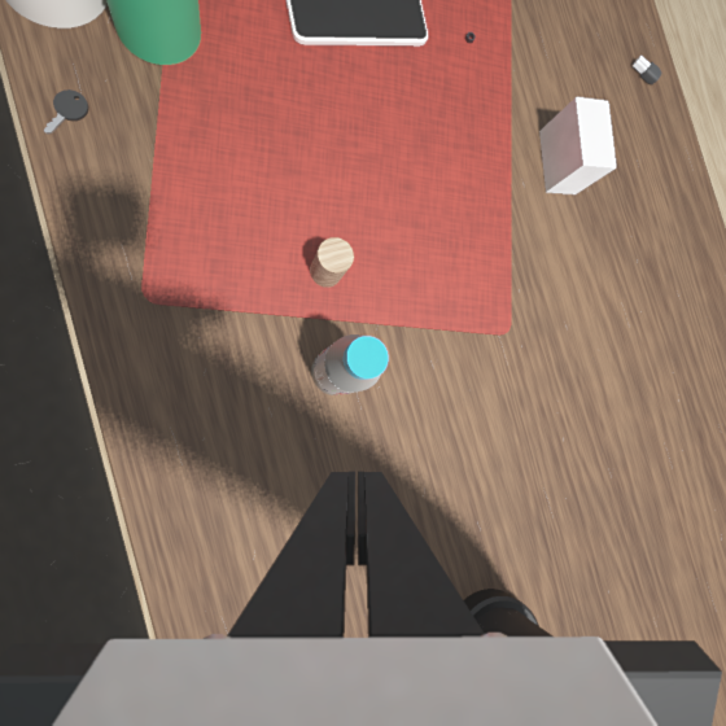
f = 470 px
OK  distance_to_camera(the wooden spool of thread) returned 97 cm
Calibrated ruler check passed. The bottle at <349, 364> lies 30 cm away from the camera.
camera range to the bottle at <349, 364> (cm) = 30
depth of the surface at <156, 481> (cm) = 36
